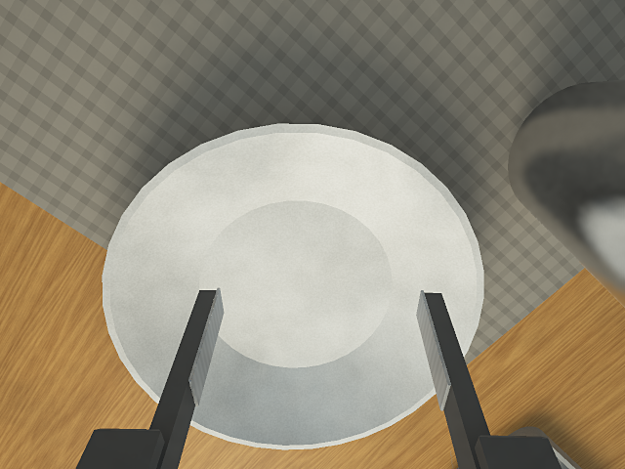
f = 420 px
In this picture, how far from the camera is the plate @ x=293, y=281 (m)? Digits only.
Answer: 0.19
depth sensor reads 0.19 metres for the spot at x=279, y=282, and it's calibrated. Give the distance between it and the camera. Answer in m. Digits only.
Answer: 0.19
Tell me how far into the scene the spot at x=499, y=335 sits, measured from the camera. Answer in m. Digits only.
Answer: 0.213
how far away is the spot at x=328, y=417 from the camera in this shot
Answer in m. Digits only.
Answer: 0.207
